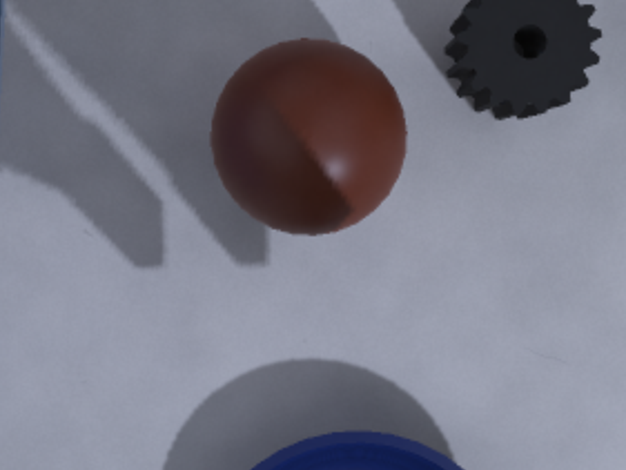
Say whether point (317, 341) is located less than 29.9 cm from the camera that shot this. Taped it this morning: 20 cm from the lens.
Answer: Yes.
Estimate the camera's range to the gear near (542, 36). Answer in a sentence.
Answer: Relative to the camera, the gear near (542, 36) sits at a depth of 17.6 cm.
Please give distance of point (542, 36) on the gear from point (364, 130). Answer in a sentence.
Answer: In the real scene, point (542, 36) on the gear and point (364, 130) are separated by 5 cm, point to point.
